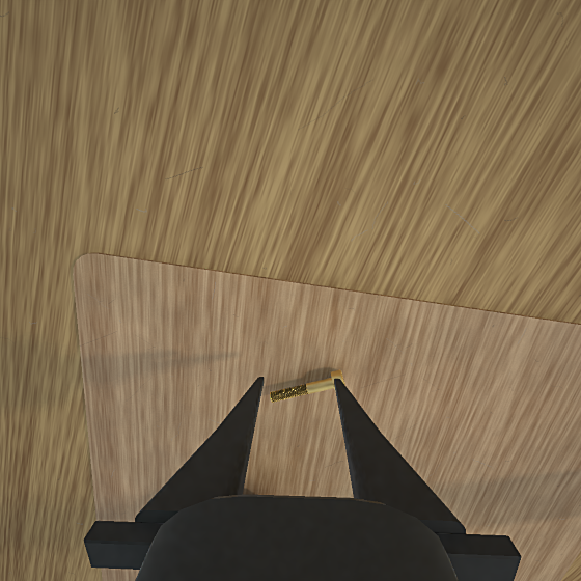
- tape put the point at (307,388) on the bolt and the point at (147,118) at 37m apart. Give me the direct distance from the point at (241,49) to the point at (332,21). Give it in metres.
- 0.05m.
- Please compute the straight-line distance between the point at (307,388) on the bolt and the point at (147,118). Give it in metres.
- About 0.2m, going by the photo. Is 37m a typo?
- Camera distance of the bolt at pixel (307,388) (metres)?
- 0.21m.
